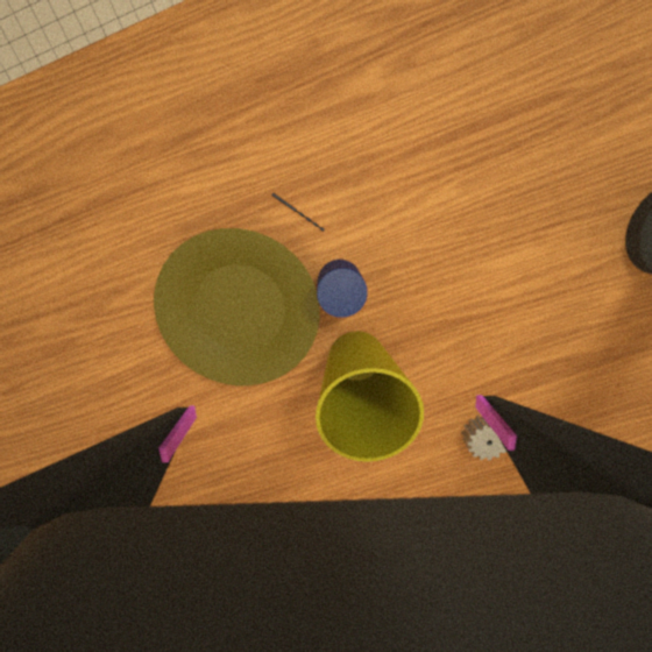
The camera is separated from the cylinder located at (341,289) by 30.4 cm.
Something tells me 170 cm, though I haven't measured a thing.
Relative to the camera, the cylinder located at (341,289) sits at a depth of 30.4 cm.
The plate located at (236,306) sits 35.5 cm from the camera.
